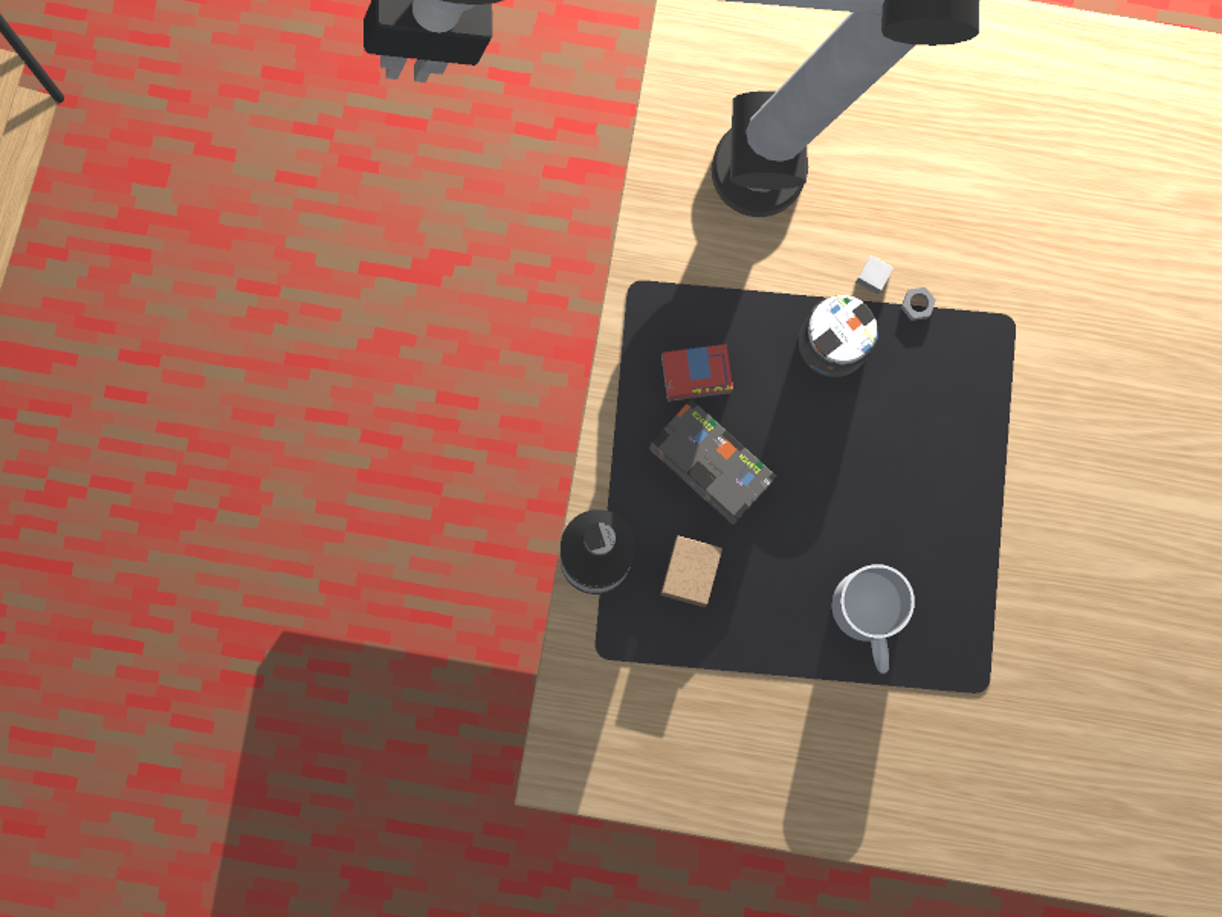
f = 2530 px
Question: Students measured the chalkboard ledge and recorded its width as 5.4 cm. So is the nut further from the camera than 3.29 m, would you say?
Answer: no

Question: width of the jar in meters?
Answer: 0.08 m

